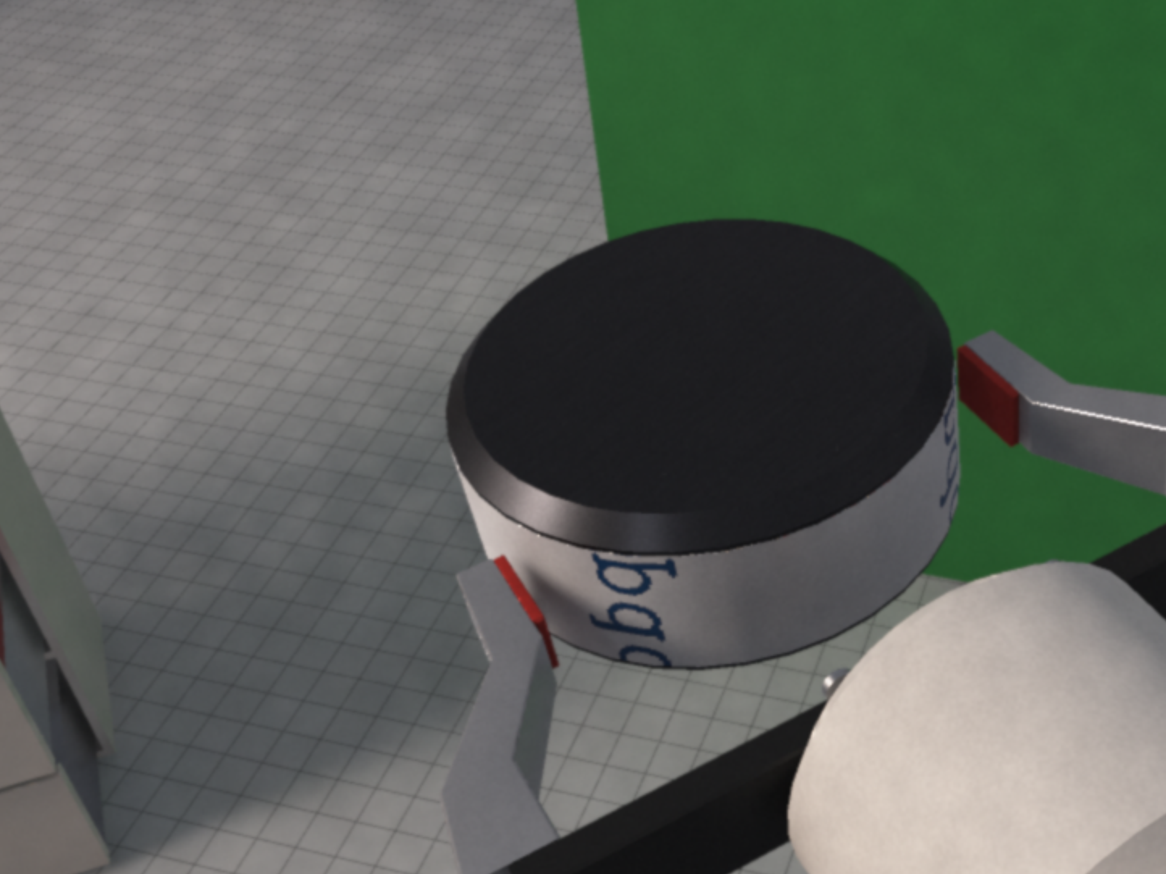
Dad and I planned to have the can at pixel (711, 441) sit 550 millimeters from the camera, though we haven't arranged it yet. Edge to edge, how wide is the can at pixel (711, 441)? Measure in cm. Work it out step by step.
Distance ≈ 25.5 cm
Edges: (460, 472), (957, 417)
Size in the image = √((957 - 460)² + (472 - 417)²) = 500 px
Focal length ≈ 1610 px
True size = distance × size in the image / focal length = 25.5 × 500 / 1610 = 7.9 cm
